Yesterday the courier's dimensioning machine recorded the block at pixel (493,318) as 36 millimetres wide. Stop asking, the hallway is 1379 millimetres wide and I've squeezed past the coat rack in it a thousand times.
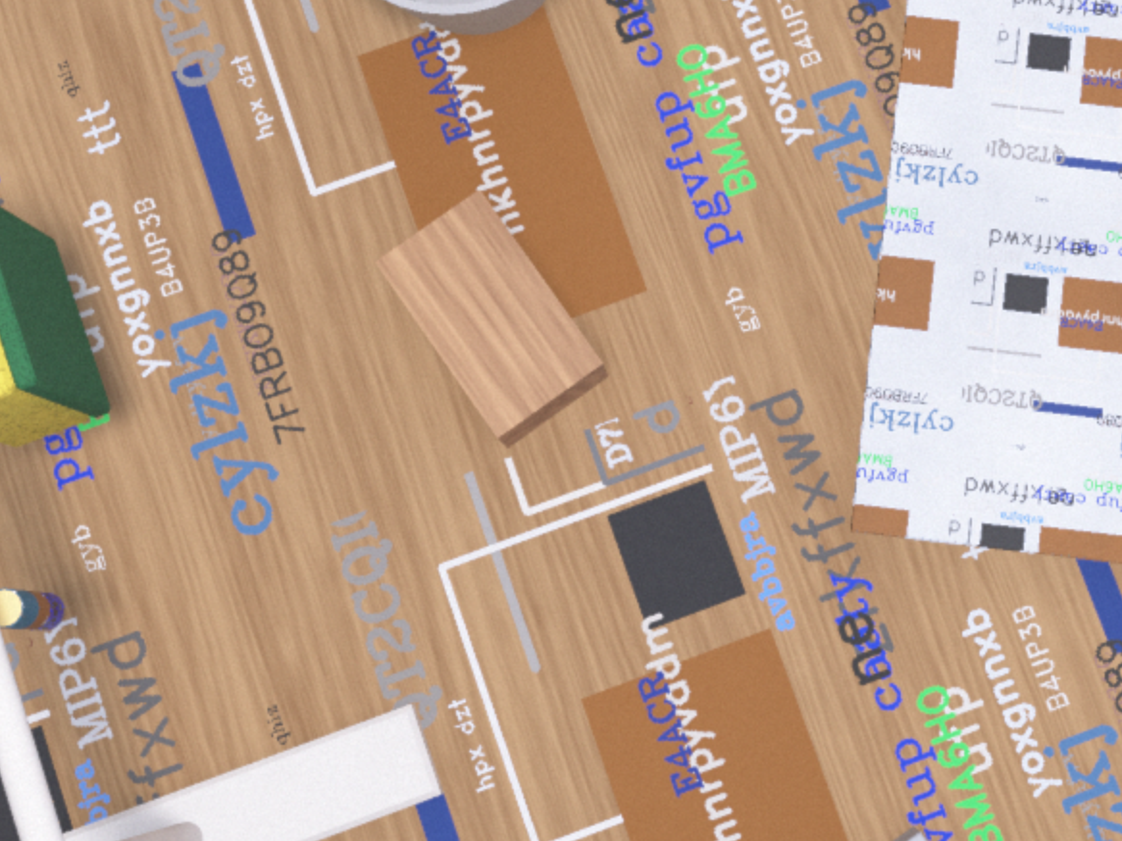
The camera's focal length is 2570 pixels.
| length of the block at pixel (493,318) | 65 millimetres |
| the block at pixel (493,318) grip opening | 36 millimetres |
